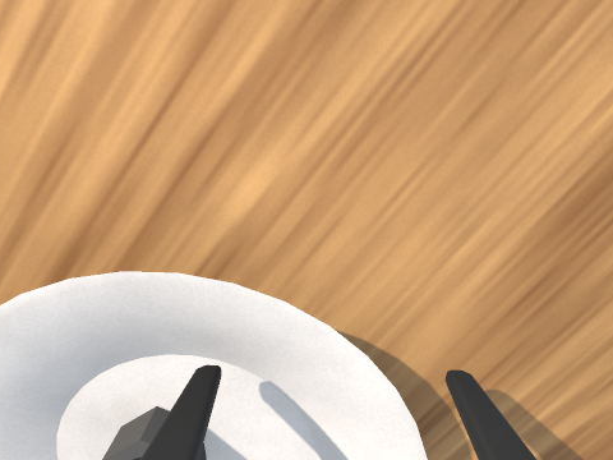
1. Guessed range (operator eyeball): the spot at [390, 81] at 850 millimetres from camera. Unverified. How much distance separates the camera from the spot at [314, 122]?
107 millimetres
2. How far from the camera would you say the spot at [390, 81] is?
103 millimetres
